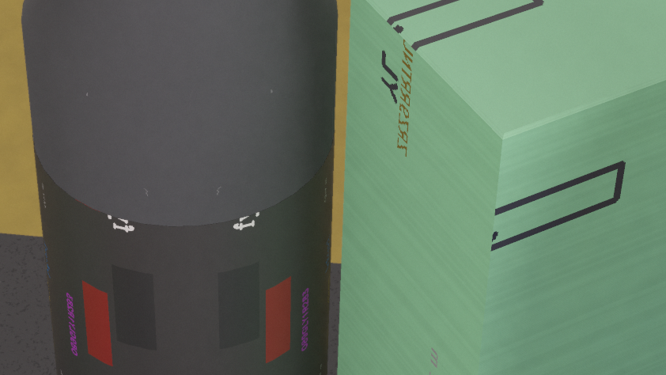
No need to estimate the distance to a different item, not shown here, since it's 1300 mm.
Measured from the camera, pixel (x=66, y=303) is 507 mm away.
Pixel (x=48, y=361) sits 640 mm from the camera.
